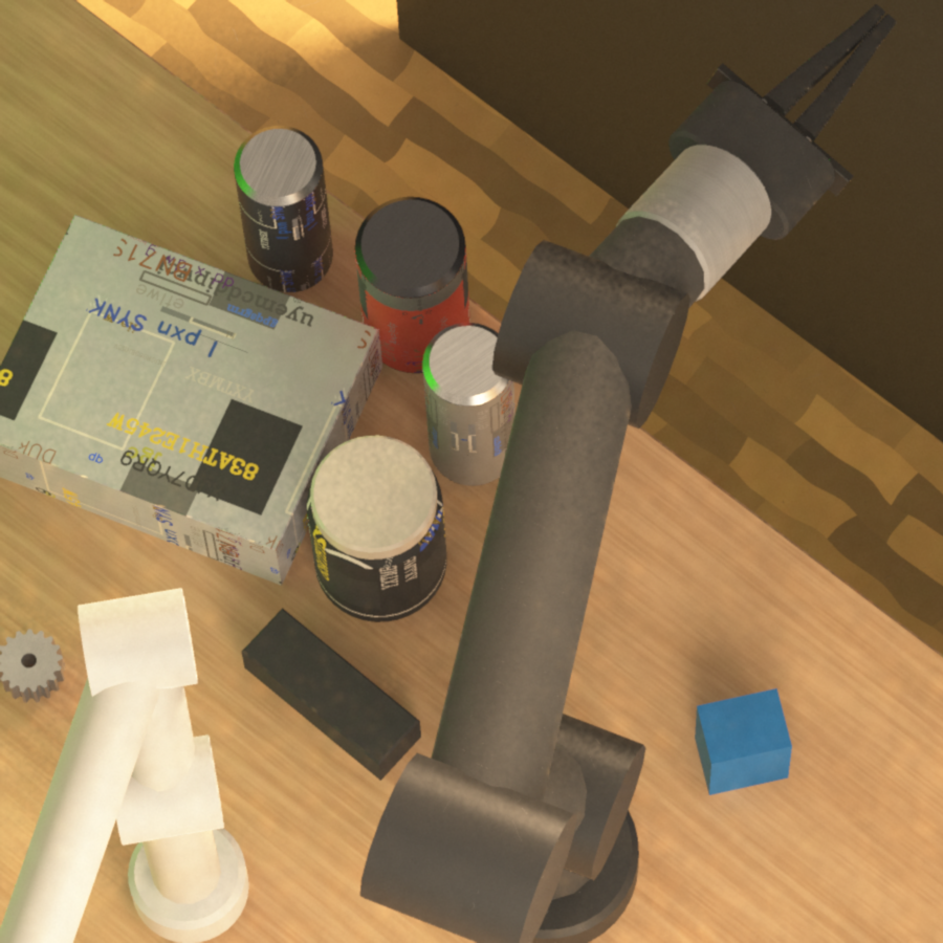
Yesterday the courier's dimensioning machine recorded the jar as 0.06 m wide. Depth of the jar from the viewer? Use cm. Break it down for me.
Physical span = 6.0 cm (as stated)
Edges: (310, 534), (443, 523)
Span in pixels = sqrt((443 - 310)^2 + (534 - 523)^2) = 133 px
Focal length: about 4830 px
Distance from the camera = focal length * physical span / span in pixels = 4830 * 6.0 / 133 = 217.9 cm
